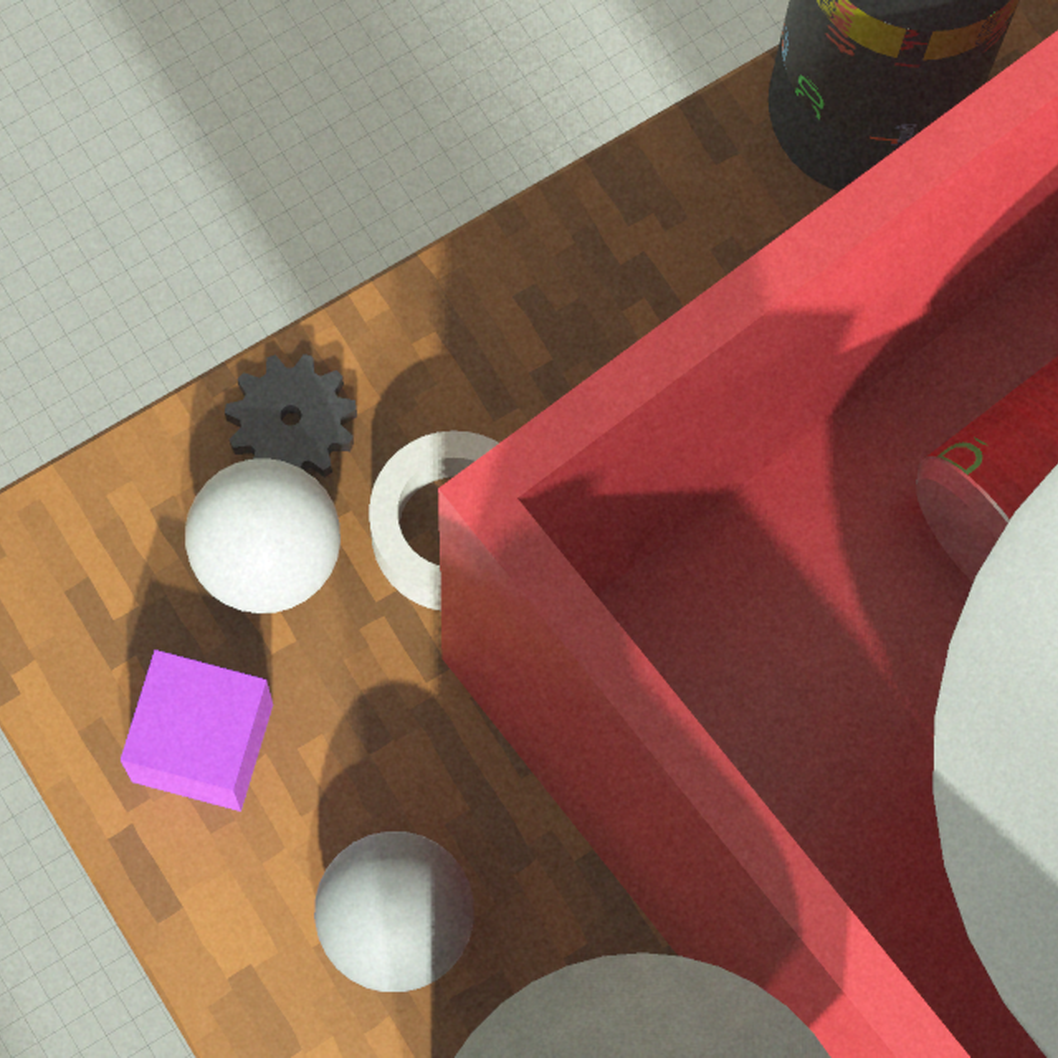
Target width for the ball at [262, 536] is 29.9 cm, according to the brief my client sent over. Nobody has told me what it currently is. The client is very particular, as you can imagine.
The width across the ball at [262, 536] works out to 4.2 cm.
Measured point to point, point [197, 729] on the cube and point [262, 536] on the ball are 5.5 cm apart.
